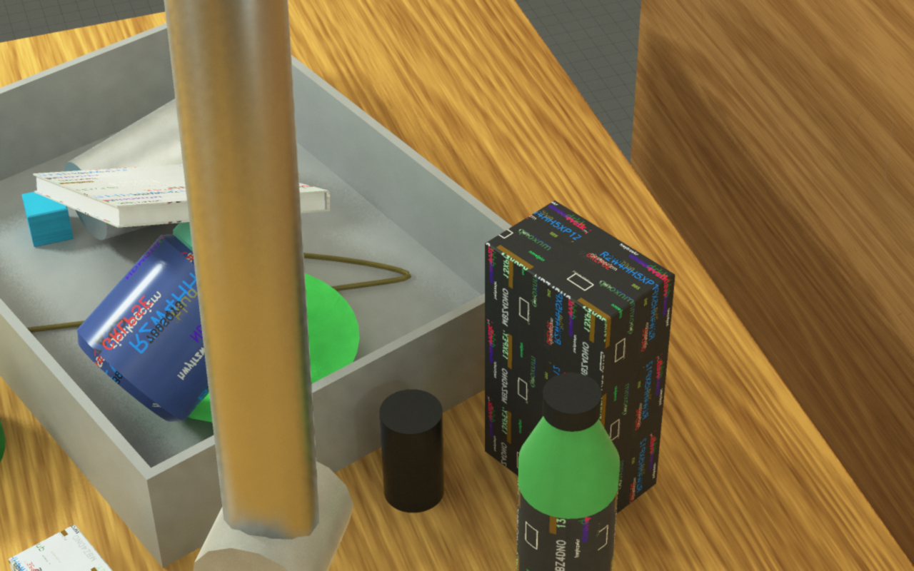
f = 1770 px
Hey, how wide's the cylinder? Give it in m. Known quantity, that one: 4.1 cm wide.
From what you told me, 0.041 metres.
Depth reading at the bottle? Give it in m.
Depth: 1.045 metres.
